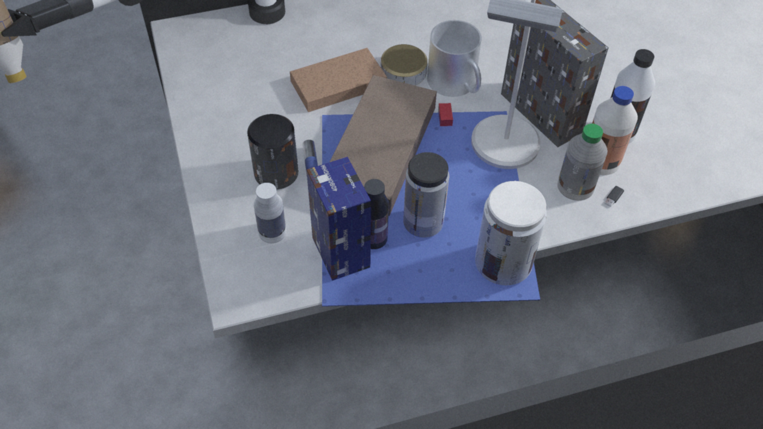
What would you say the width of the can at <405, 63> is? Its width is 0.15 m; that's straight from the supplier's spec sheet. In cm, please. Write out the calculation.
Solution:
True size = 15.0 cm (as stated)
No estimate is needed, so the answer is 15.0 cm.
